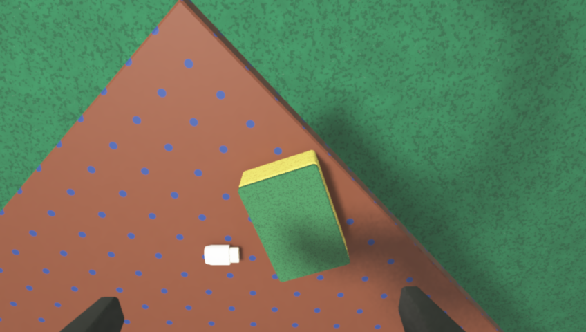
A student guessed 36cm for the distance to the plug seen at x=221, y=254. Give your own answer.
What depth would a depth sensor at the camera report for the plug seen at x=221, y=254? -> about 35cm
